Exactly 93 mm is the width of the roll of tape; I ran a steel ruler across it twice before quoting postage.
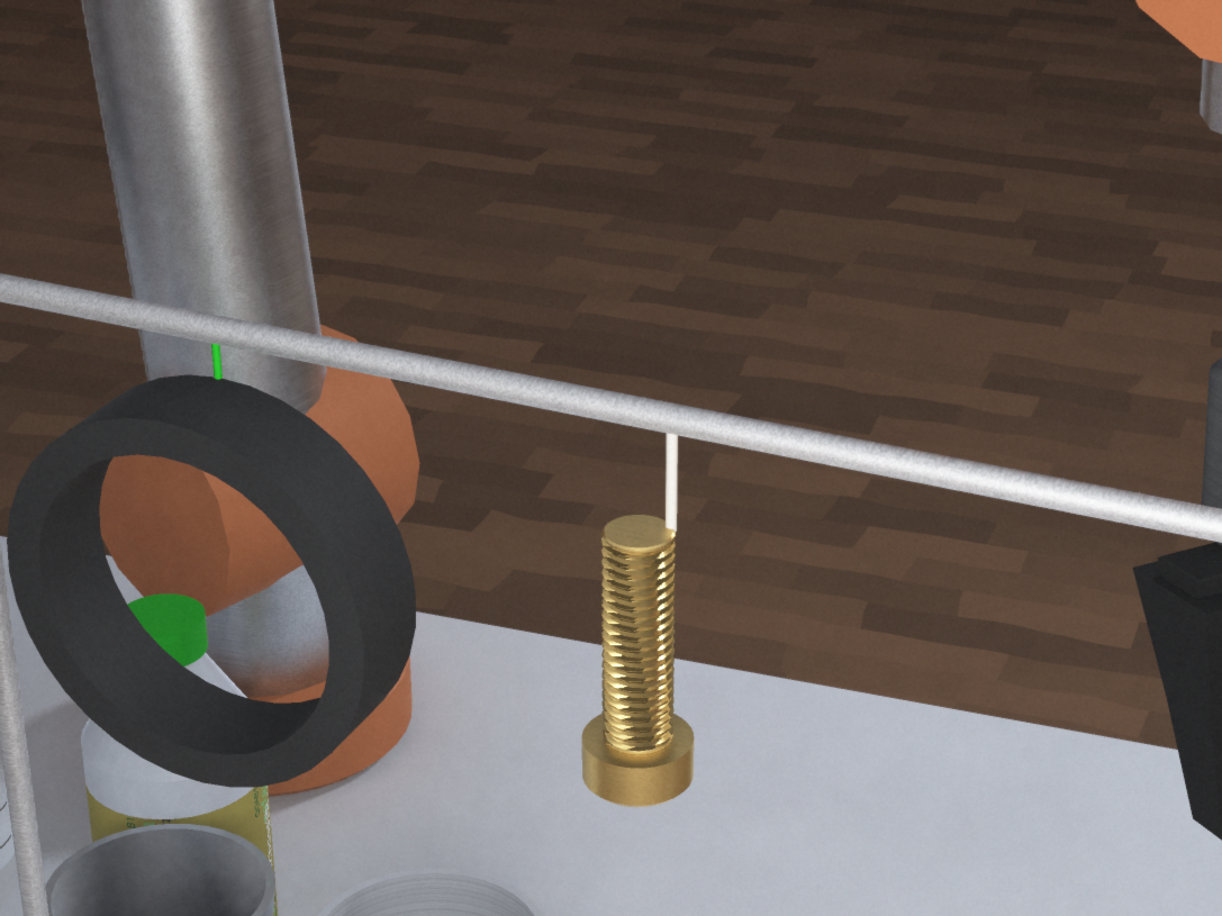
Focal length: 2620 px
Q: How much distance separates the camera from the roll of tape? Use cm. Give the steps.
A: True span = 9.3 cm (as stated)
Edge pixels: (66, 433), (358, 724)
Apparent span = sqrt((358 - 66)^2 + (724 - 433)^2) = 412 px
Distance = focal length * true span / apparent span = 2620 * 9.3 / 412 = 59.1 cm
